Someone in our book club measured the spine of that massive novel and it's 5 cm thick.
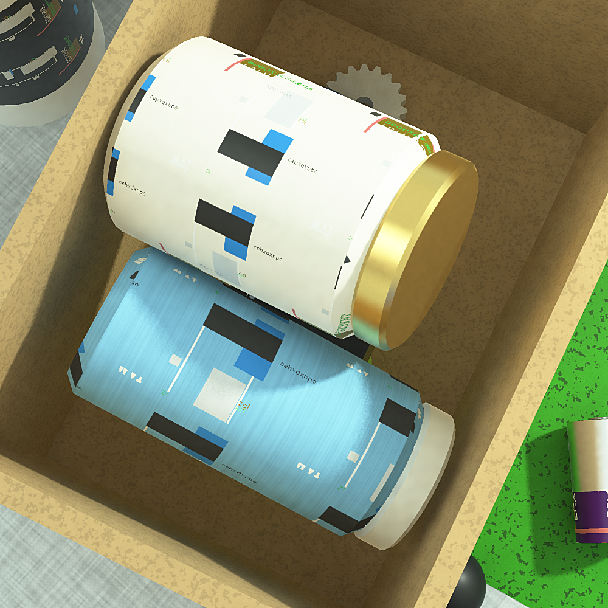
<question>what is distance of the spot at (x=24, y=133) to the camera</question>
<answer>72 cm</answer>
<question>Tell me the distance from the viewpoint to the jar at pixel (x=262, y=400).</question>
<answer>52 cm</answer>
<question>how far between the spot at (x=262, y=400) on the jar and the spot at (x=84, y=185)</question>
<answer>11 cm</answer>
